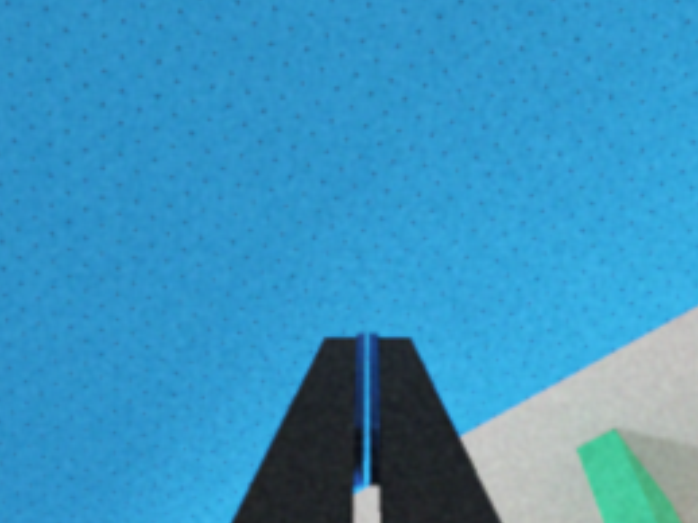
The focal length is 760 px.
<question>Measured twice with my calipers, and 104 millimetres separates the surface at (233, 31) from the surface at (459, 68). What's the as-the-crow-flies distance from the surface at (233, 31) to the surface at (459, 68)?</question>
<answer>104 millimetres.</answer>
